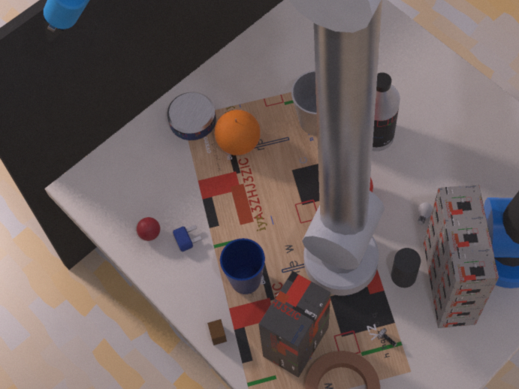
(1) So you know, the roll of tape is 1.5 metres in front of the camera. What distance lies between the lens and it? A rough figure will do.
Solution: 1.5 metres
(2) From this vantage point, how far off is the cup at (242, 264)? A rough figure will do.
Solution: 1.6 metres
